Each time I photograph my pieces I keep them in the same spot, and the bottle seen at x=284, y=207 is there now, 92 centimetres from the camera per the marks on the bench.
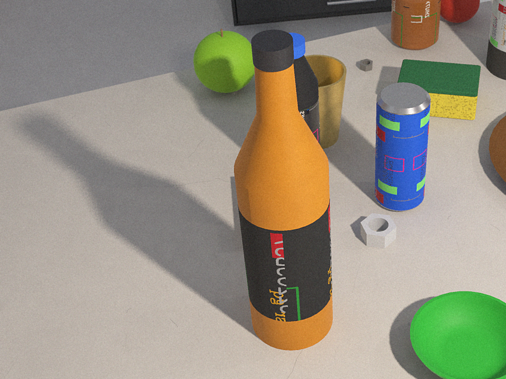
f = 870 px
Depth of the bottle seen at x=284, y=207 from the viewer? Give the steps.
Depth = 92.0 cm (as stated)
No estimate is needed, so the answer is 92.0 cm.
